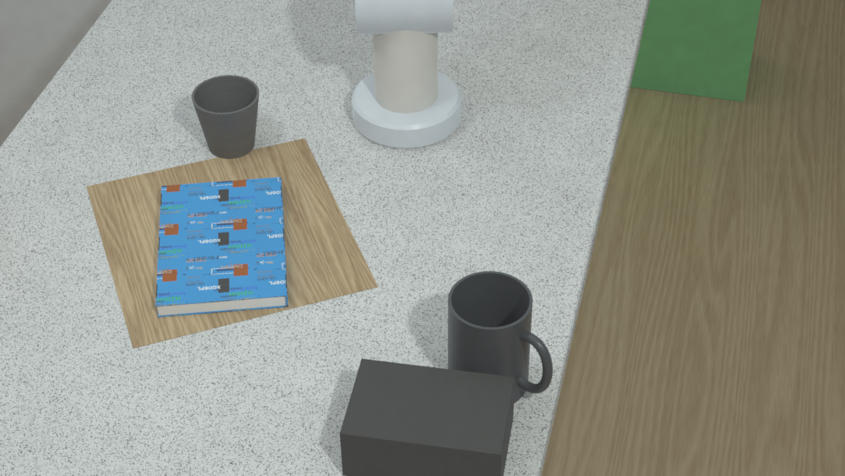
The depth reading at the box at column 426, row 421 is 132 cm.
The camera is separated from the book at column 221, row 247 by 158 cm.
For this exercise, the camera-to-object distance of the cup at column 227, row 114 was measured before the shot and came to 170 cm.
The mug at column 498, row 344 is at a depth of 138 cm.
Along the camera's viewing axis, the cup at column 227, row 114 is 170 cm out.
